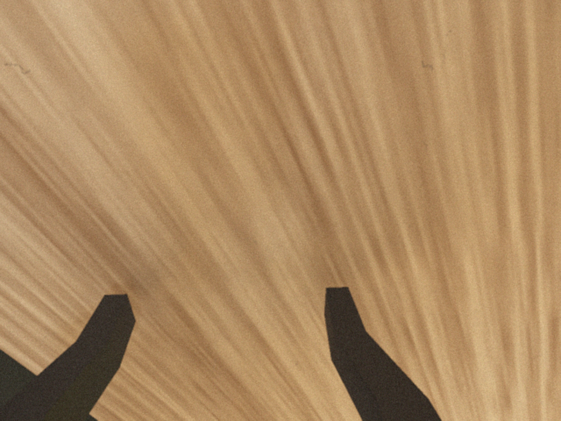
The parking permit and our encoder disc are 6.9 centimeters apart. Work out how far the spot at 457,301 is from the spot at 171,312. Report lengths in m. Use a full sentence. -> Taking depth into account, the spot at 457,301 and the spot at 171,312 are 0.101 meters apart.
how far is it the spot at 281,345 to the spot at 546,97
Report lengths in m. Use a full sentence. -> Measured in 3D, the distance from the spot at 281,345 to the spot at 546,97 is 0.116 meters.
